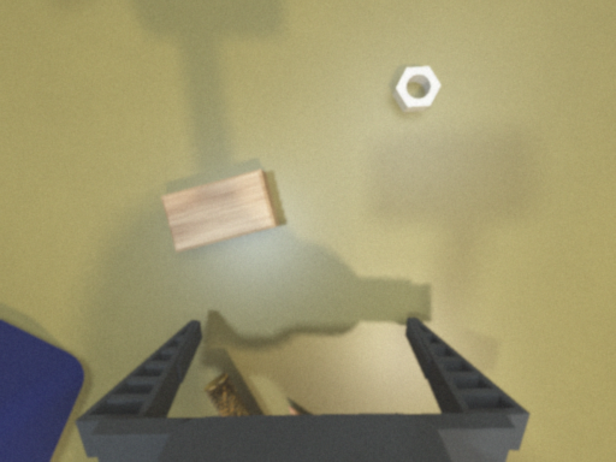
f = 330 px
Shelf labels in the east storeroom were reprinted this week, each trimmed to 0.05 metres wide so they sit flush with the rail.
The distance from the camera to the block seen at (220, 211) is 0.14 metres.
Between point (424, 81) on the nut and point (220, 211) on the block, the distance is 0.11 metres.
